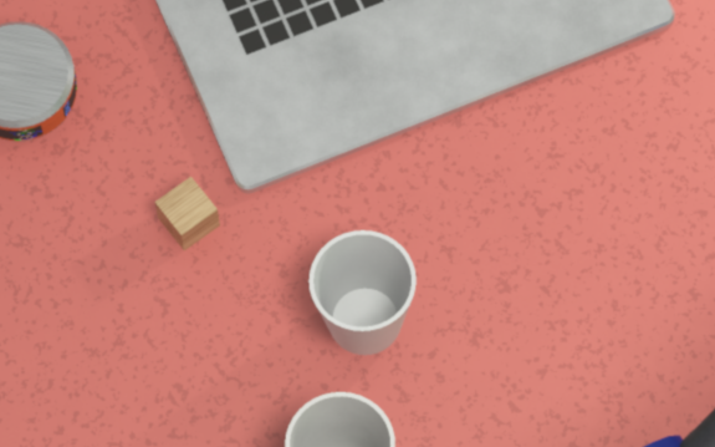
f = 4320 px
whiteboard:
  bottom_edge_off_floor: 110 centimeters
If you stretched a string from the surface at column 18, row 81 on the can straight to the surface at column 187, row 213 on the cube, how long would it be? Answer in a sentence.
The vector from the surface at column 18, row 81 on the can to the surface at column 187, row 213 on the cube has a length of 16 centimeters.
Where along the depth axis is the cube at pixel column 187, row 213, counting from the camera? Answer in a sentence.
The range from the camera to the cube at pixel column 187, row 213 is 316 centimeters.
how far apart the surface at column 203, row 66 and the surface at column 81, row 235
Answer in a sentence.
Between the surface at column 203, row 66 and the surface at column 81, row 235, the distance is 16 centimeters.
